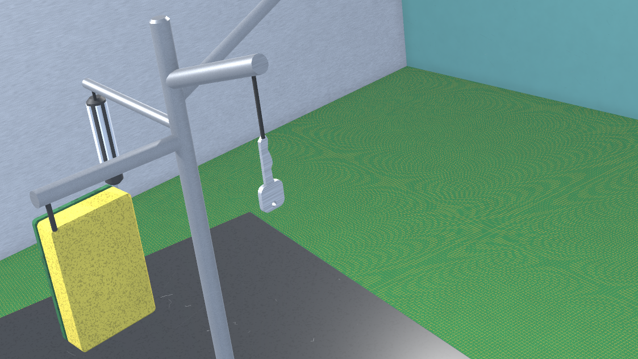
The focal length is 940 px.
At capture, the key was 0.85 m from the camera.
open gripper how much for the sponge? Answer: 0.095 m
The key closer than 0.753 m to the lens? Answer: No
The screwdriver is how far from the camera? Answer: 1.049 m
